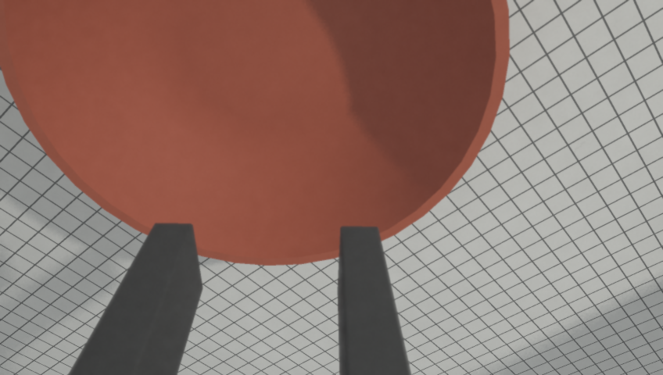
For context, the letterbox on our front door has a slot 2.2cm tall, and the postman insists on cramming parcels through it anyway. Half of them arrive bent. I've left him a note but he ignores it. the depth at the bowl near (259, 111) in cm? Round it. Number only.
15

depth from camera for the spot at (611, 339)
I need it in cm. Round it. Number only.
22

